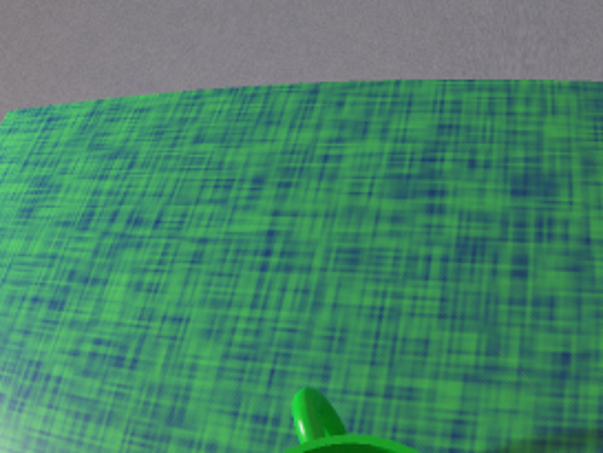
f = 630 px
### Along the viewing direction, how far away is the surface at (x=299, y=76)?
169.2 cm

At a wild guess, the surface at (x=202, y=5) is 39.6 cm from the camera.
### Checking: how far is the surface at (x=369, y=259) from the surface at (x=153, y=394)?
15.1 cm

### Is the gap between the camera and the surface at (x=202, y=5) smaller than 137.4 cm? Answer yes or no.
no

